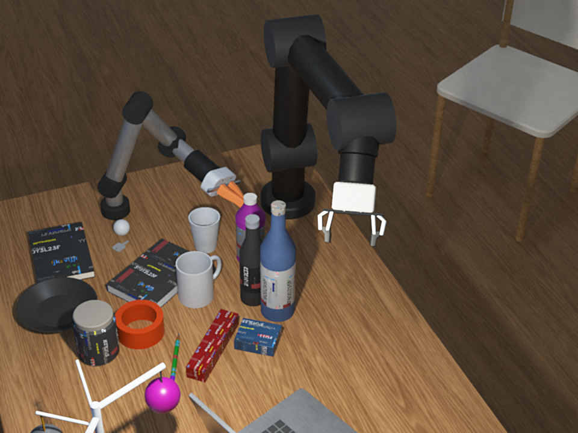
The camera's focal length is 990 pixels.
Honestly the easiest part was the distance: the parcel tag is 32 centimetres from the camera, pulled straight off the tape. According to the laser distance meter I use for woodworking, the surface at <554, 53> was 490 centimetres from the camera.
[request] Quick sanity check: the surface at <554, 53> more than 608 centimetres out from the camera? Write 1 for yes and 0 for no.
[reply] 0
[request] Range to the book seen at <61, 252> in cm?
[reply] That's 258 centimetres.
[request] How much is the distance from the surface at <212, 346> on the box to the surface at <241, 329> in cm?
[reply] Straight line: 9 centimetres.
